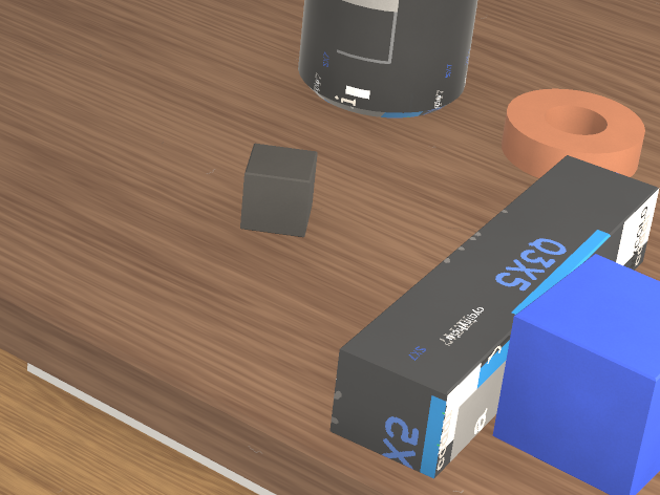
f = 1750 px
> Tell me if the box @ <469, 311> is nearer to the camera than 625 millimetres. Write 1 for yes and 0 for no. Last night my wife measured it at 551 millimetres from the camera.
1
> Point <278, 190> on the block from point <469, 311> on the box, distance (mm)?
111 millimetres
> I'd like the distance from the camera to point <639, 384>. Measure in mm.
508 millimetres
